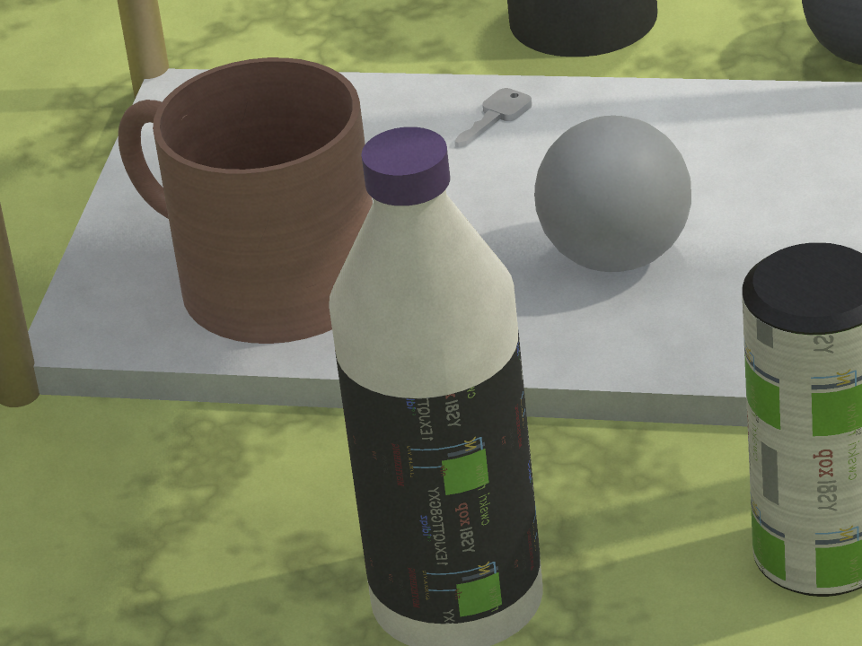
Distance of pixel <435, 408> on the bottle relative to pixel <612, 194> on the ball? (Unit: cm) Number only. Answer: 21.6
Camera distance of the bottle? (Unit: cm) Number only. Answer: 112.2
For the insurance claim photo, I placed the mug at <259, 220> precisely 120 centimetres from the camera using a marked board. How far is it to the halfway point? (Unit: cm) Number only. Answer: 60
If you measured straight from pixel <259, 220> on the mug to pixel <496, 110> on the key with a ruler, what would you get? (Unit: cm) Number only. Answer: 18.1
